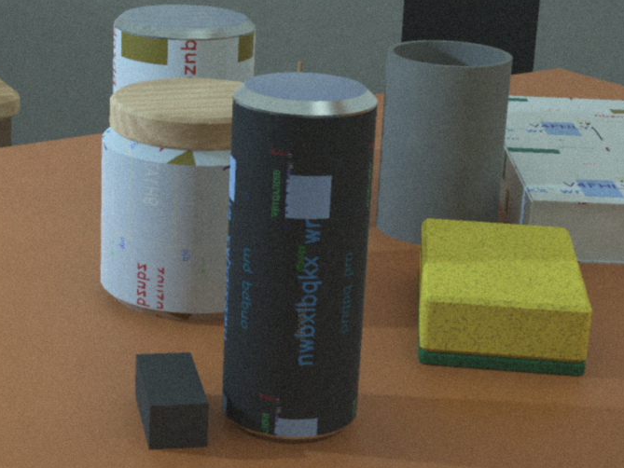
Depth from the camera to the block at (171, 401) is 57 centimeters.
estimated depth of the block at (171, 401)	57 centimeters.
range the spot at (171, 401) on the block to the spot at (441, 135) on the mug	27.1 centimeters.
